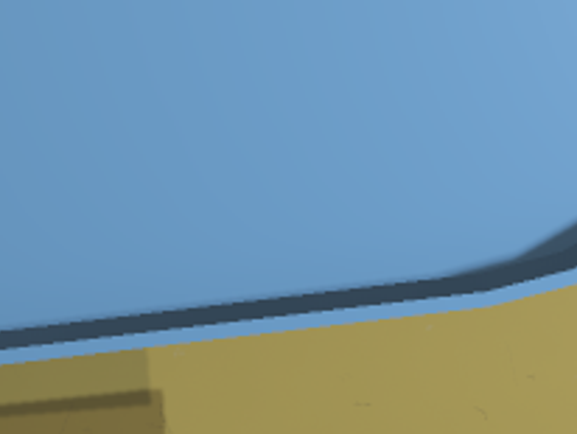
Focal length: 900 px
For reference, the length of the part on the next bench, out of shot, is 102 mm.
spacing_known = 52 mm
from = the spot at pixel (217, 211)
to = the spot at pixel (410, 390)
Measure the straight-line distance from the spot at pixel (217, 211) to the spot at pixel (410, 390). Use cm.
5.2 cm
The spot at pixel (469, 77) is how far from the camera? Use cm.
about 14.2 cm
